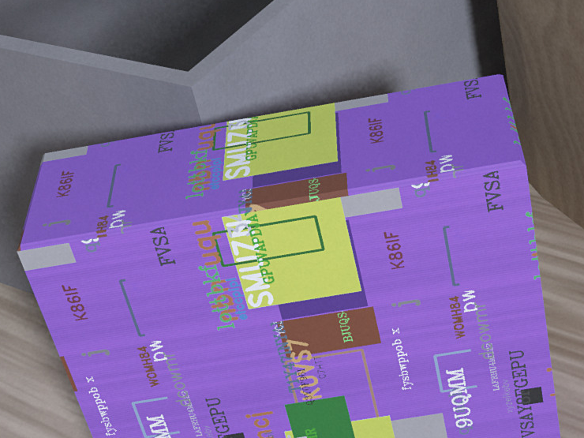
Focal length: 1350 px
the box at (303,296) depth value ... 23 cm.
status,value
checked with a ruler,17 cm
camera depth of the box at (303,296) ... 17 cm.
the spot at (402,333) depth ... 17 cm.
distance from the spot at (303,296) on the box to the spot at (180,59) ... 14 cm.
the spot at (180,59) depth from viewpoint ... 30 cm.
